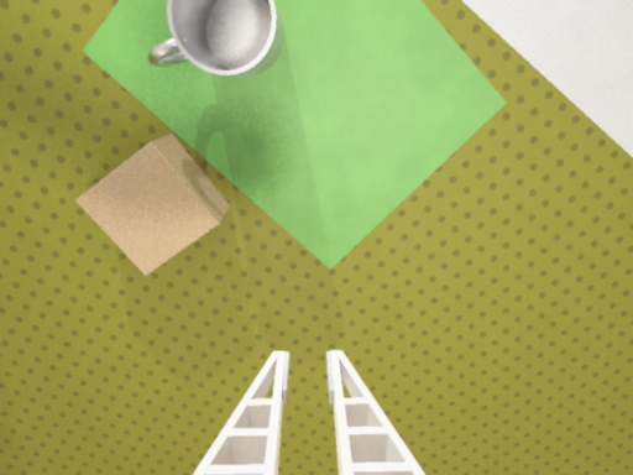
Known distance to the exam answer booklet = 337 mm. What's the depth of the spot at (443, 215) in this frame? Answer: 472 mm
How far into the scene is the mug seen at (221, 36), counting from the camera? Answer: 400 mm
